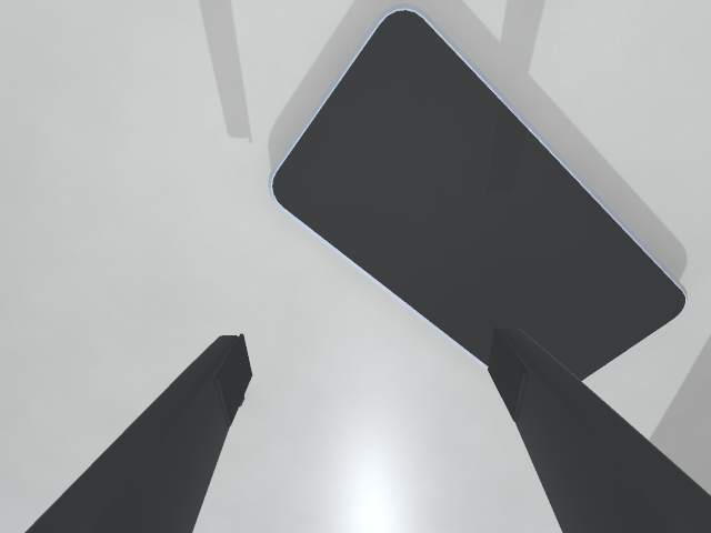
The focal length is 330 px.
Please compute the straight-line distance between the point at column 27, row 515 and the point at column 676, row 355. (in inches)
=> 14.8 in
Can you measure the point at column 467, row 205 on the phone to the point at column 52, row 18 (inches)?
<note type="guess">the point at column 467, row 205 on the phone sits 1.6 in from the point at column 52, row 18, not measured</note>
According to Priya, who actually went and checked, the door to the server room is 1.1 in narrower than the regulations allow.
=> 5.7 in
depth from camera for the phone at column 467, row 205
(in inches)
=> 4.4 in
